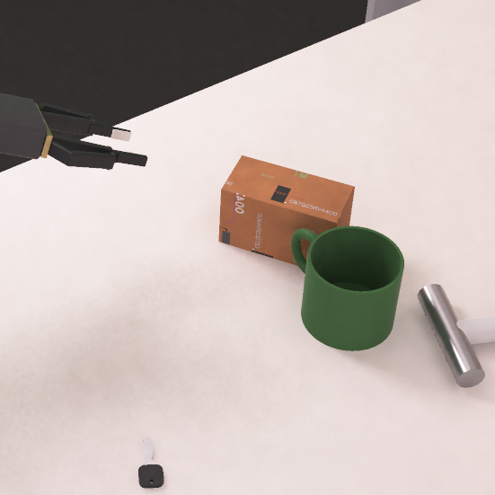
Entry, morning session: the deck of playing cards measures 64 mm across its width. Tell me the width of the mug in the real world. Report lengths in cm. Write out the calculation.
Distance: about 115.0 cm
Endpoints: (302, 291), (400, 285)
Apparent size = sqrt((400 - 302)^2 + (291 - 285)^2) = 98 px
Focal length: about 1210 px
Physical size = distance * apparent size / focal length = 115.0 * 98 / 1210 = 9.3 cm
